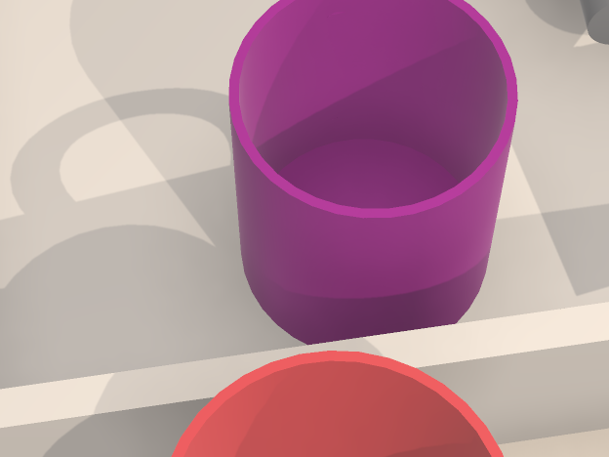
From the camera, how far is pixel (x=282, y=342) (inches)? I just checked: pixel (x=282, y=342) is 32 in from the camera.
32 in.
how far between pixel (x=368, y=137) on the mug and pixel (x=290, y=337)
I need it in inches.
4.3 in.
